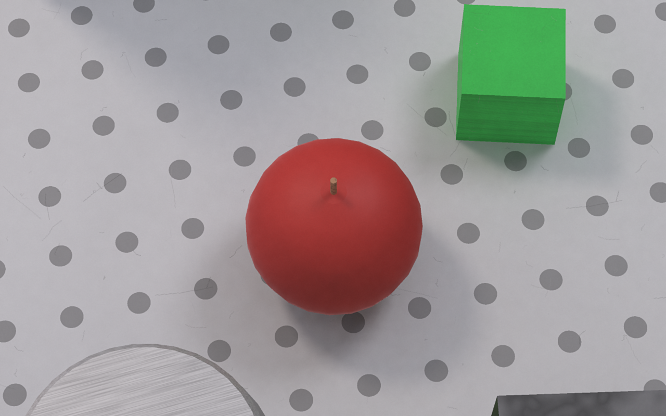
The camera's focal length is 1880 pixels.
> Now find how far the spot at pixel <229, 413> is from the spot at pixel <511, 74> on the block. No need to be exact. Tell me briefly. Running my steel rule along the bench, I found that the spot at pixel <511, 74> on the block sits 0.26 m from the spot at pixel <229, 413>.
It comes to 0.26 m.
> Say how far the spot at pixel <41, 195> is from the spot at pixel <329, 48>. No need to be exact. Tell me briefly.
It comes to 0.16 m.
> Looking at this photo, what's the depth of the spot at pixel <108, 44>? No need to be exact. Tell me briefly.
0.94 m from the camera.
